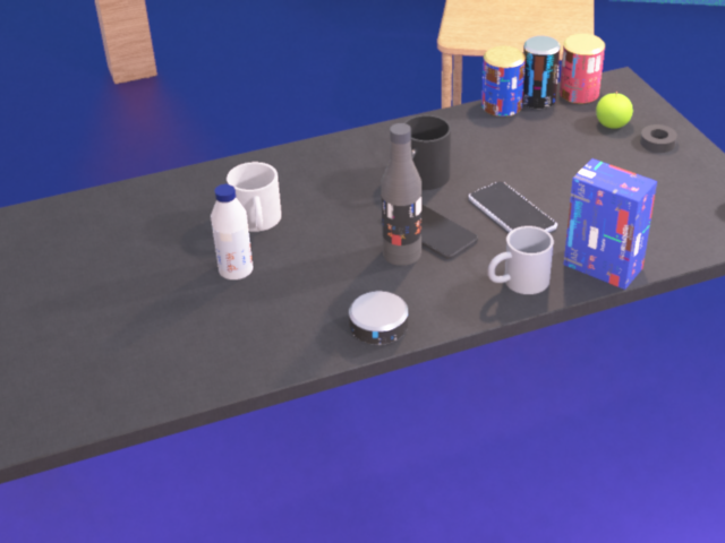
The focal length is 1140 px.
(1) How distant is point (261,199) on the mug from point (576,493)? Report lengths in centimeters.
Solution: 116 centimetres
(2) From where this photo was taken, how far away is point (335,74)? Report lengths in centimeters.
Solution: 402 centimetres
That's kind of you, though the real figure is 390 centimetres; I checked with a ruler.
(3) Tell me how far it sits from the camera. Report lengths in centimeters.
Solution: 390 centimetres
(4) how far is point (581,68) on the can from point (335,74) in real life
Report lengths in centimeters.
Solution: 199 centimetres
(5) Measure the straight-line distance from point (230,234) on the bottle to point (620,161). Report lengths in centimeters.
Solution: 69 centimetres
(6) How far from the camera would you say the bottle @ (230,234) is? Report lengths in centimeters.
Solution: 164 centimetres
